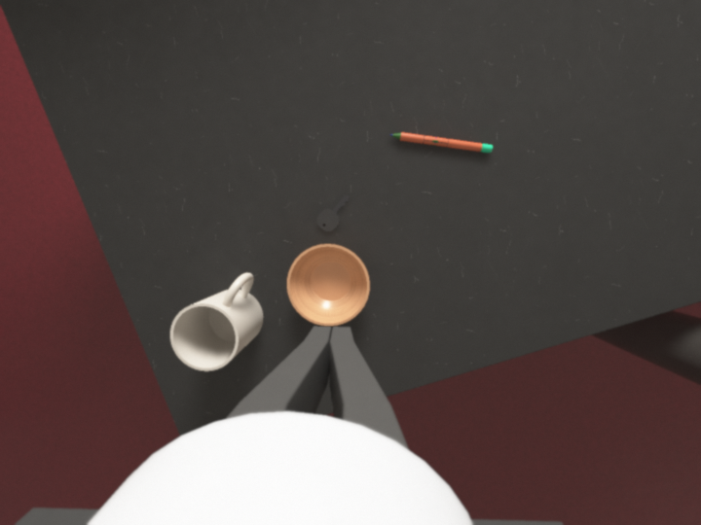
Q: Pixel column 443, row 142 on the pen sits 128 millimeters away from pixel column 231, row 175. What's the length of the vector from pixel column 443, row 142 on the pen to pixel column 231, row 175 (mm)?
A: 128
